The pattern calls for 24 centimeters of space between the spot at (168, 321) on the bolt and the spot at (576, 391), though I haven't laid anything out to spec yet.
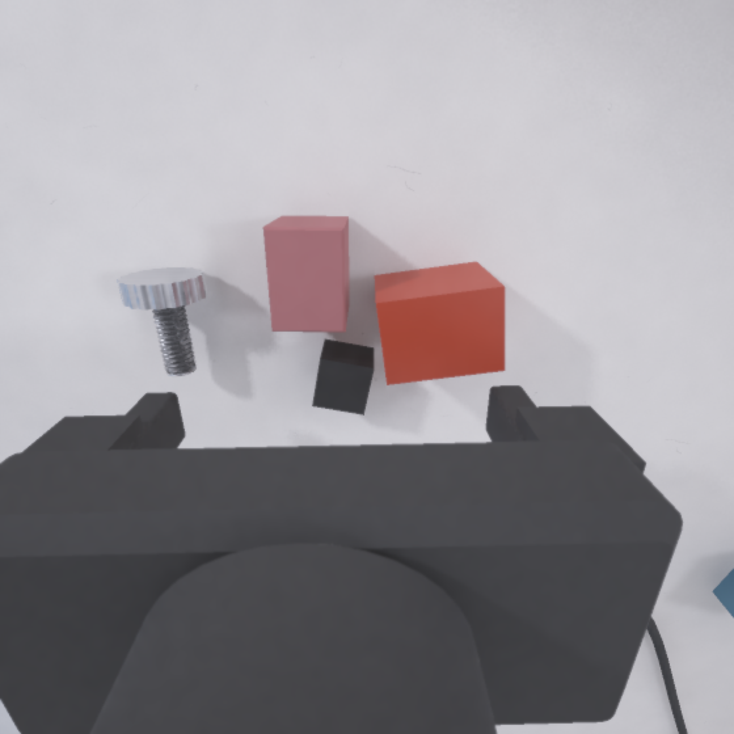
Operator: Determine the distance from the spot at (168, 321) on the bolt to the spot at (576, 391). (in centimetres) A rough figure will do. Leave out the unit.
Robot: 17
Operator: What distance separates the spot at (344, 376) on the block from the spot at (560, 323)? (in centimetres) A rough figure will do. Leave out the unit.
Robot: 9
